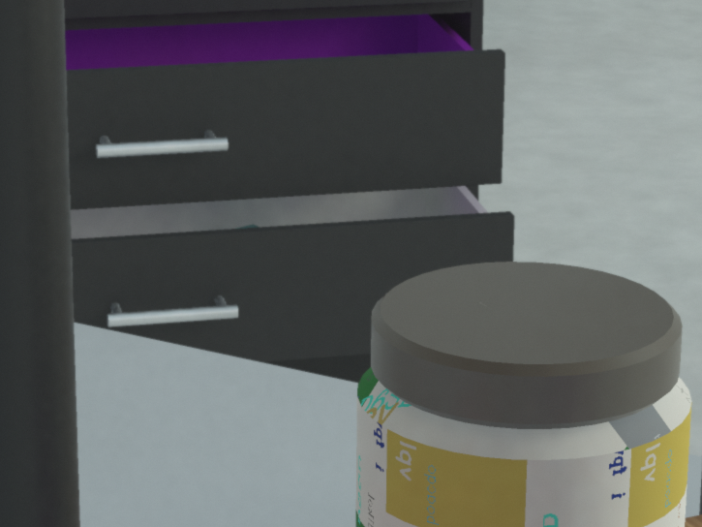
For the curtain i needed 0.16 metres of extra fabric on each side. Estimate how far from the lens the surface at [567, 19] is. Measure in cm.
396.9 centimeters
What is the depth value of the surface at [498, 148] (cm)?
226.1 centimeters
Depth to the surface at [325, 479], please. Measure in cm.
83.7 centimeters
